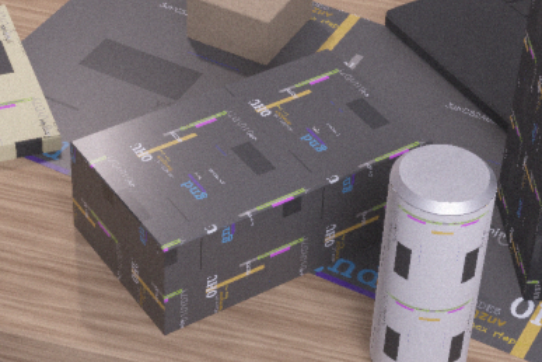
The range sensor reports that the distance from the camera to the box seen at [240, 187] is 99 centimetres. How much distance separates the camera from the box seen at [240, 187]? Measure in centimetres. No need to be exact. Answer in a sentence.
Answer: The stated value is 99 centimetres.
